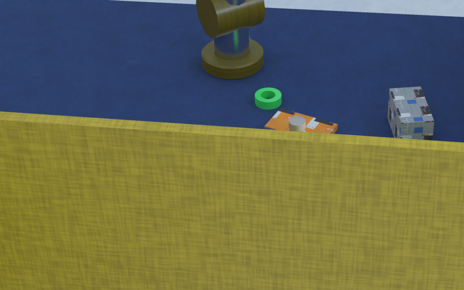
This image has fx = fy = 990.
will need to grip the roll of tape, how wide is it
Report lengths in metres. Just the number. 0.06
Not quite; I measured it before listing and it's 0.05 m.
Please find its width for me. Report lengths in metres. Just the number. 0.05
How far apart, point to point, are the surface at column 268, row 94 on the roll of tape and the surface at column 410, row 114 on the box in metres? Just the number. 0.3
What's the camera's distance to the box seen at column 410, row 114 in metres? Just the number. 1.74
